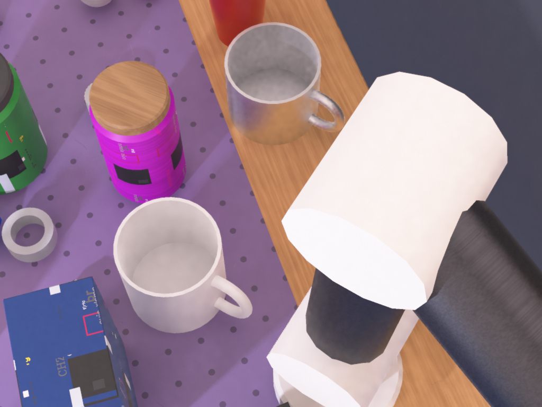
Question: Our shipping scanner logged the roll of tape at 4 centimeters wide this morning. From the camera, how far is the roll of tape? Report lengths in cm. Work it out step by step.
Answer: Real size = 4.0 cm (as stated)
Opposite edges: (6, 246), (53, 223)
Size in the image = sqrt((53 - 6)**2 + (246 - 223)**2) = 52 px
Focal length ~ 990 px
Distance from the camera = focal length * real size / size in the image = 990 * 4.0 / 52 = 76.2 cm
